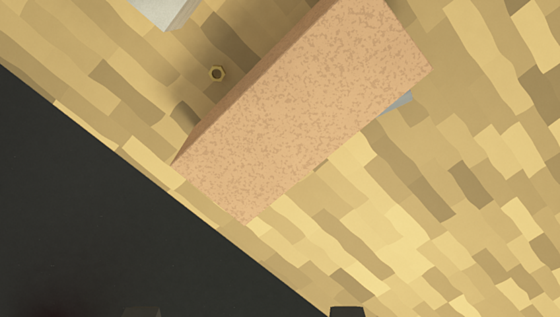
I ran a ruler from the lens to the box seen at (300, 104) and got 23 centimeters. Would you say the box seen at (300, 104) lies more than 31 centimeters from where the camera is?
No.
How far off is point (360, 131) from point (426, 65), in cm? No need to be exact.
12 centimeters.
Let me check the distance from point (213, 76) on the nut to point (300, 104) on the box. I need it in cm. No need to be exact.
11 centimeters.
